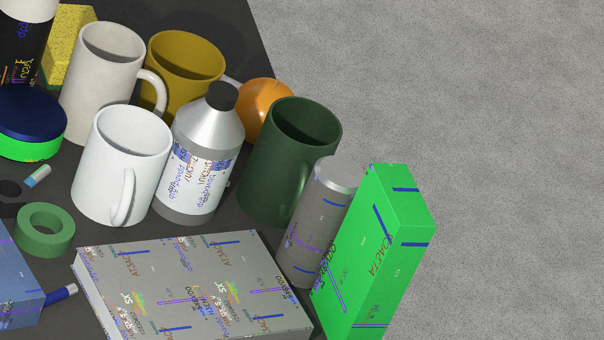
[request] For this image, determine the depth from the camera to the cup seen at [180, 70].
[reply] 205 cm
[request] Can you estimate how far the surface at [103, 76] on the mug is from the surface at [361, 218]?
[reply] 30 cm
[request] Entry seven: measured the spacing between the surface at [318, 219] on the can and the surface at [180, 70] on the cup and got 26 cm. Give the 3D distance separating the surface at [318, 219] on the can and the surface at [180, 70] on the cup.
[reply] 26 cm
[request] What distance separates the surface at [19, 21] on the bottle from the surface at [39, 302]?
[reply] 30 cm
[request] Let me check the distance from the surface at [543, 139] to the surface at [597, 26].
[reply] 41 cm
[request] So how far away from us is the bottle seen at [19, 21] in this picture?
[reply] 179 cm
